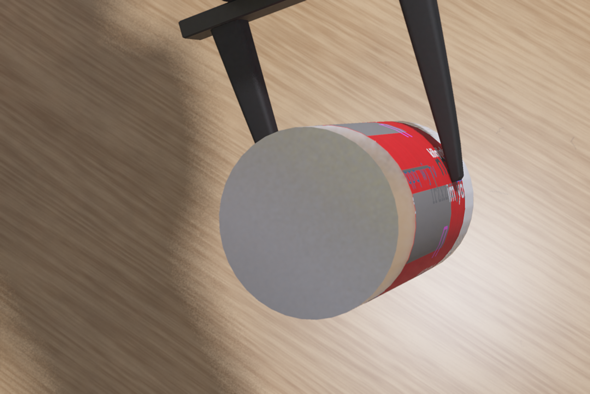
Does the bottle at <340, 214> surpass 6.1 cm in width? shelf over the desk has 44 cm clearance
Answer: No
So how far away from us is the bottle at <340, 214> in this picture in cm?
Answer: 28.4
